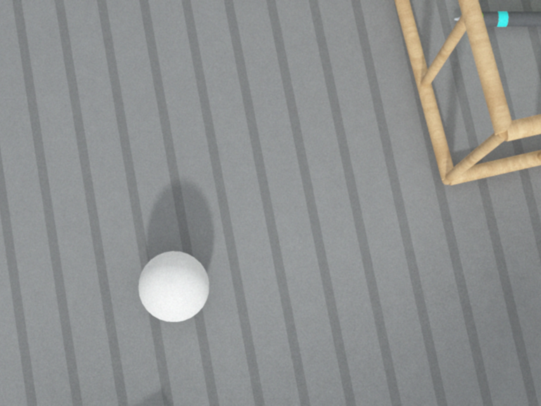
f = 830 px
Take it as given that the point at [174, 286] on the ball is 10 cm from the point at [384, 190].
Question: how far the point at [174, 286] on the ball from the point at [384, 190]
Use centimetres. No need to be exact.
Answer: 10 cm

